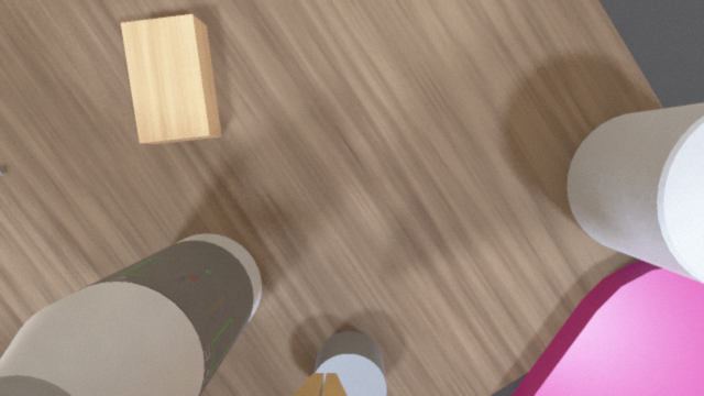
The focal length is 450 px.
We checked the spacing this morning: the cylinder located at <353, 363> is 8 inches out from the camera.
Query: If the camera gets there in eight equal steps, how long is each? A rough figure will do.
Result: 1 inch
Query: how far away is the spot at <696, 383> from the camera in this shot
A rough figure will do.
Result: 9 inches
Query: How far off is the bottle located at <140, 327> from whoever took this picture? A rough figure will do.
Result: 5 inches
